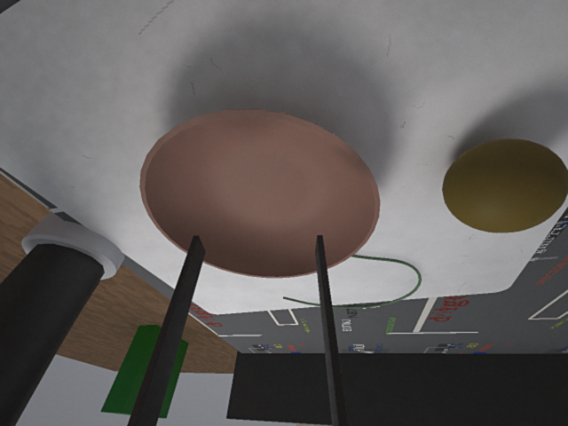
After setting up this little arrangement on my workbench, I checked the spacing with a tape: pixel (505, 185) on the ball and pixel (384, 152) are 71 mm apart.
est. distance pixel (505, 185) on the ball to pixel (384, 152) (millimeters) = 71
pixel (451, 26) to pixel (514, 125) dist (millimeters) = 83
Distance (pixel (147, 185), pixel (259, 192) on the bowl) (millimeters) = 83
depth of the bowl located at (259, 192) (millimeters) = 203
